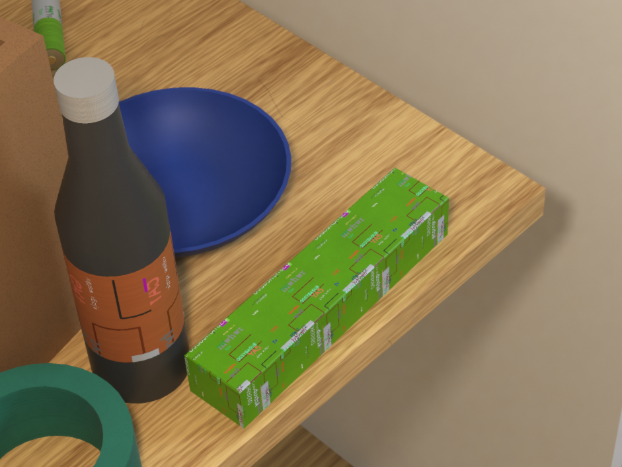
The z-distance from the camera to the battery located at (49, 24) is 1.116 m.
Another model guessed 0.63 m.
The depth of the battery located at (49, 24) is 1.116 m.
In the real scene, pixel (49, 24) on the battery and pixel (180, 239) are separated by 0.225 m, point to point.
